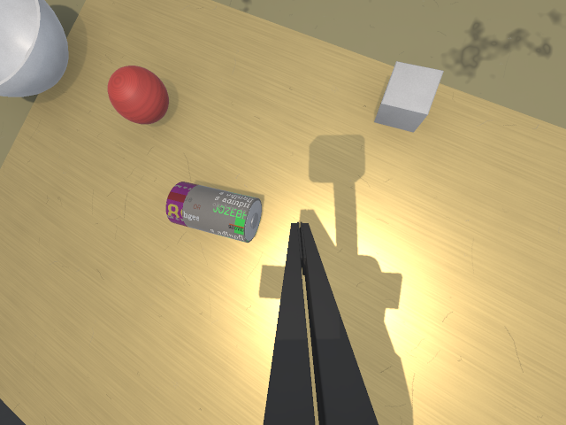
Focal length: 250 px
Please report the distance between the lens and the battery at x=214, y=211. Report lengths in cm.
16.7 centimeters.
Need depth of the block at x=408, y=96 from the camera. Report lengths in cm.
15.2 centimeters.
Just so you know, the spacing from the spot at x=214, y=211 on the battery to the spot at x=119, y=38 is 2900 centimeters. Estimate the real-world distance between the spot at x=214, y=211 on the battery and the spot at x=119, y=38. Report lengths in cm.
Roughly 21 centimeters. The 2900 centimeters figure must have the wrong number or unit.
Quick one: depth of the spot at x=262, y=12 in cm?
20.9 centimeters.
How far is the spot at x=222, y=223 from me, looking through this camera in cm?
16.6 centimeters.
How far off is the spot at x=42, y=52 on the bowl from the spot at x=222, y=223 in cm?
21.5 centimeters.
